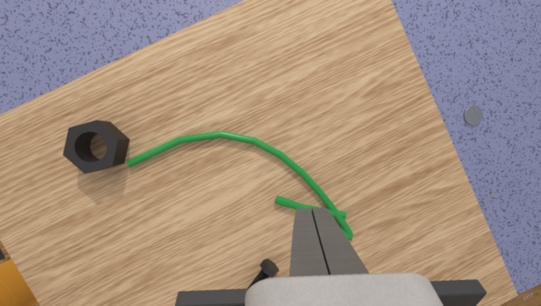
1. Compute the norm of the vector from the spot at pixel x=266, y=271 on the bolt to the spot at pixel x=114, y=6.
I get 26.6 centimeters.
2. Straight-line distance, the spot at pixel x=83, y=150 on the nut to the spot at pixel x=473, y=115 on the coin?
I get 35.5 centimeters.
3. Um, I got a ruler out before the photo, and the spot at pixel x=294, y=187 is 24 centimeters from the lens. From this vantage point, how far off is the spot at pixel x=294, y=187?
It's 24 centimeters away.
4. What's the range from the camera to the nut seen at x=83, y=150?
It's 21.5 centimeters away.
